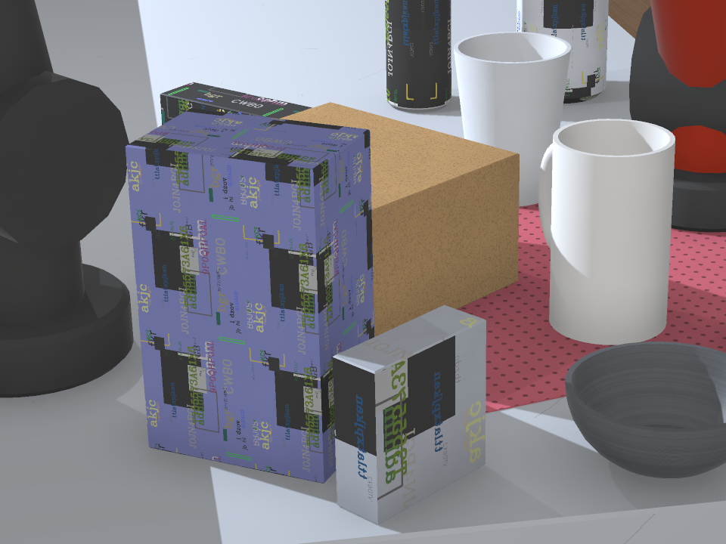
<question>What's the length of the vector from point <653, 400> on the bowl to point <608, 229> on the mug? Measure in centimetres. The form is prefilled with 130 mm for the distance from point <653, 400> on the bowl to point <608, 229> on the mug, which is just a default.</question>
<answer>11.4cm</answer>
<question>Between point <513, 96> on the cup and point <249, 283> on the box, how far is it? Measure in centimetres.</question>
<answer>39.1cm</answer>
